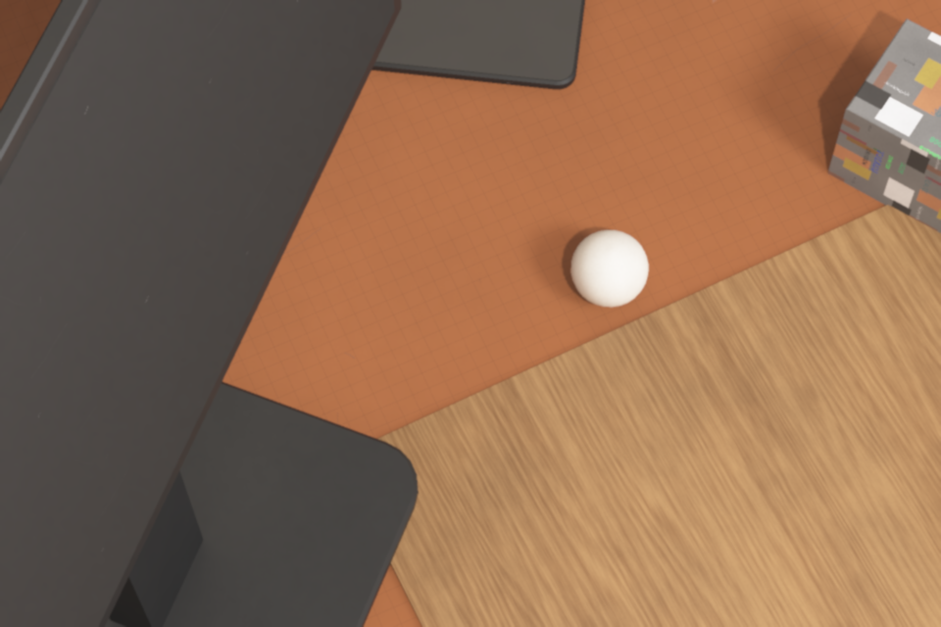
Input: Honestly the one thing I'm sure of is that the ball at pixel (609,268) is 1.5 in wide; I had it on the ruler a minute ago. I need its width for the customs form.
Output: 1.5 in.
